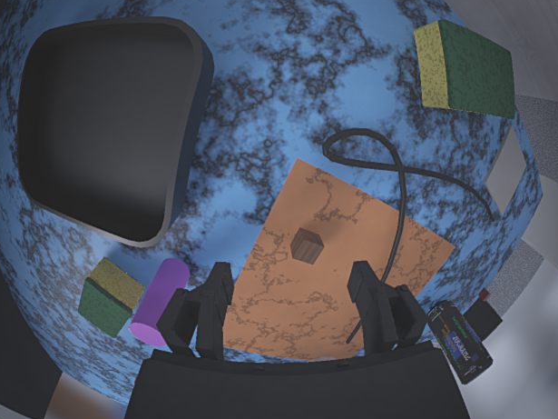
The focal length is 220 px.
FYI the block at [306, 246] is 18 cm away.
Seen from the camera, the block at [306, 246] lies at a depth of 18 cm.
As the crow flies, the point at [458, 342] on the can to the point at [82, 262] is 53.9 cm.
